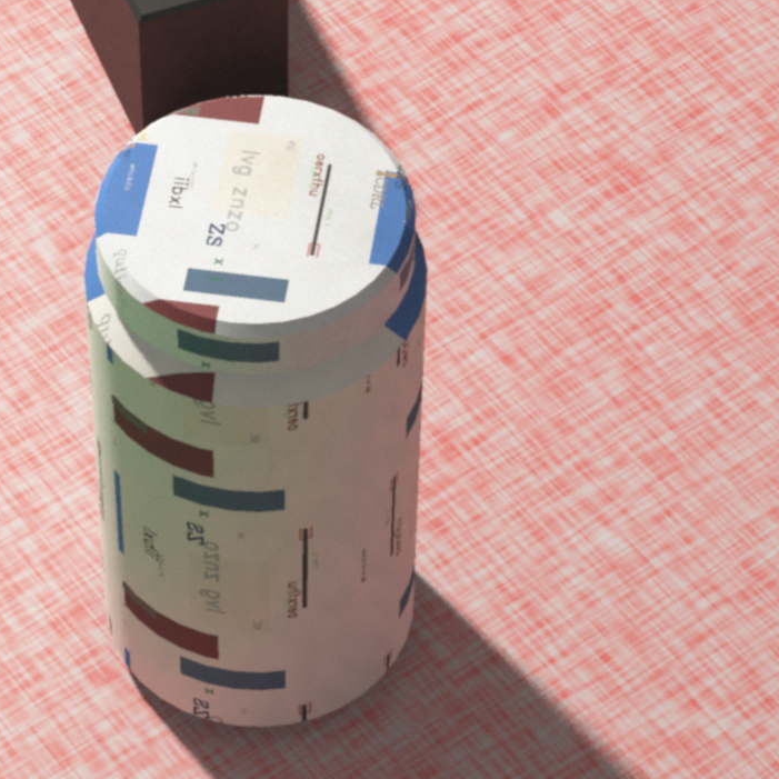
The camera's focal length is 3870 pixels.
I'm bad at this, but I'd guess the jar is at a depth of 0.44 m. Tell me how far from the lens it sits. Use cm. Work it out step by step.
Actual size ≈ 6.7 cm
Opposite edges: (92, 411), (420, 411)
Size in pixels = 420 − 92 = 328 px
Depth = focal length × actual size / size in pixels = 3870 × 6.7 / 328 = 79.1 cm
